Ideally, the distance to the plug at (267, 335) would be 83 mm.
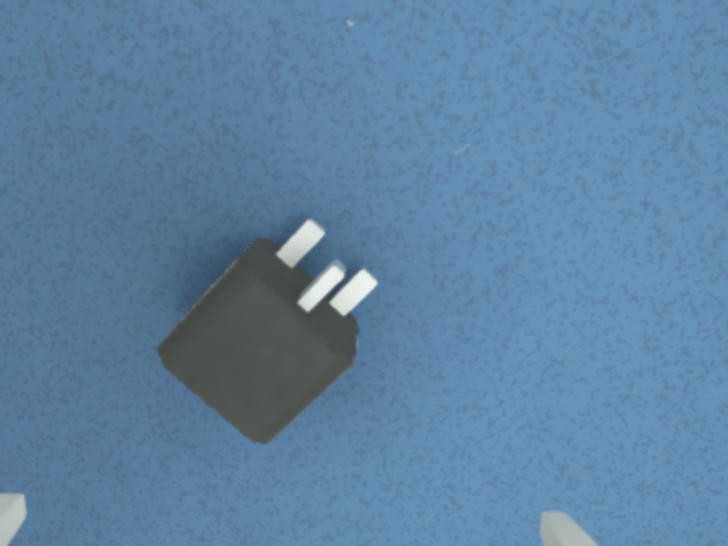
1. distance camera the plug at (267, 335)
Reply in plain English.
I'd say 176 mm.
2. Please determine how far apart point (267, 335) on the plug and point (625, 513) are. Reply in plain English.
Just about 145 mm.
